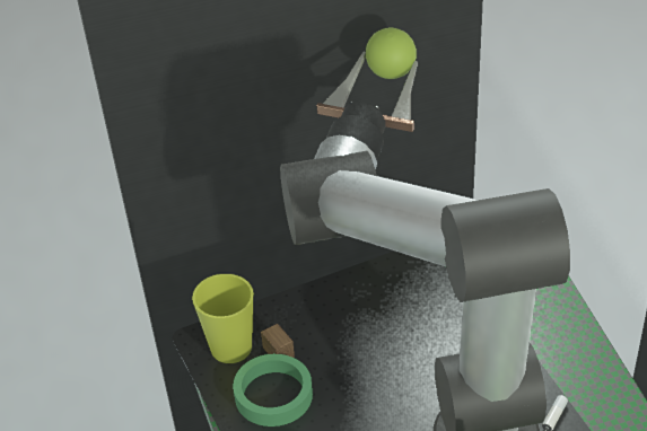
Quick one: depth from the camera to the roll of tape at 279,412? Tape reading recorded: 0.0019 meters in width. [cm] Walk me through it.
0.0019 meters can't be right, so I'll go by the picture.
Physical size ≈ 9.5 cm
Edges: (234, 390), (311, 390)
Size in the image = 311 - 234 = 77 px
Focal length ≈ 1340 px
Depth = focal length * physical size / size in the image = 1340 * 9.5 / 77 = 165.3 cm
